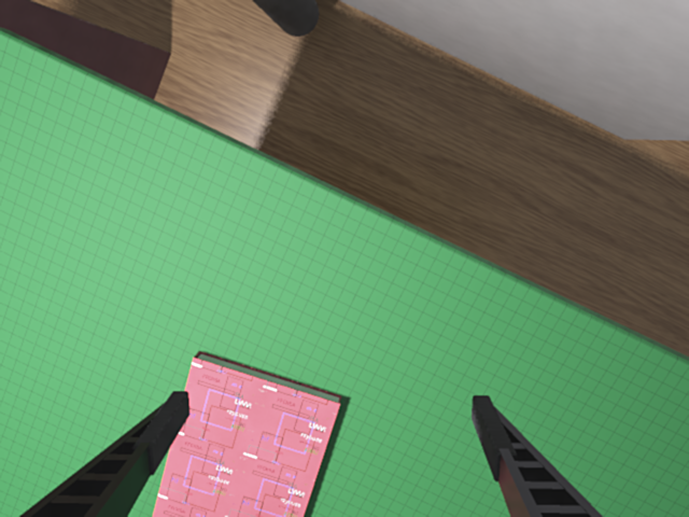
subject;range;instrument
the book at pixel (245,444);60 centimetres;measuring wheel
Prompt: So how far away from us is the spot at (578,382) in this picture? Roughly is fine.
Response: Around 58 centimetres.

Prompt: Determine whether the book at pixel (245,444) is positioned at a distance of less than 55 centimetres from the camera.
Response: No.

